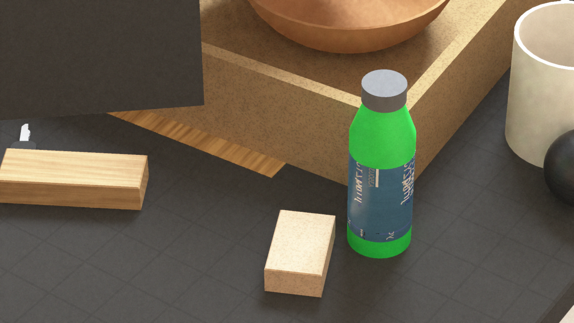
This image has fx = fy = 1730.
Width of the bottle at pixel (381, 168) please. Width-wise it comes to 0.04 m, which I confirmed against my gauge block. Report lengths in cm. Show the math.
Actual span ~ 4.0 cm (as stated)
So the width is 4.0 cm.
